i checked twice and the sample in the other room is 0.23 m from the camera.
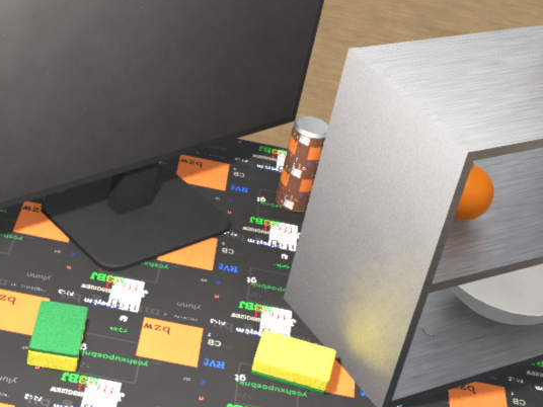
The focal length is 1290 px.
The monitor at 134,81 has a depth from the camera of 1.59 m.
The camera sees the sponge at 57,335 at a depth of 1.49 m.
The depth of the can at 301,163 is 1.79 m.
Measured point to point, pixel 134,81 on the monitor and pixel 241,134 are 0.25 m apart.
